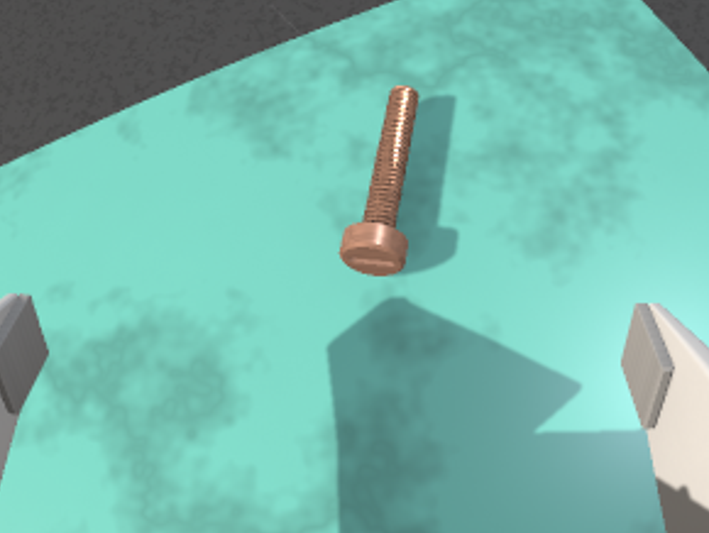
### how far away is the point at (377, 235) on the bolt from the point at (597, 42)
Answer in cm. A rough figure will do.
approximately 9 centimetres

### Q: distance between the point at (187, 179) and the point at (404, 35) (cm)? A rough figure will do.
approximately 8 centimetres

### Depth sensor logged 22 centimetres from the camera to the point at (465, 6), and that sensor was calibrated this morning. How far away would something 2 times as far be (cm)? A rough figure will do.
44 centimetres

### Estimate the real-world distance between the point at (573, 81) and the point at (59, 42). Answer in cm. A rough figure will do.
approximately 17 centimetres

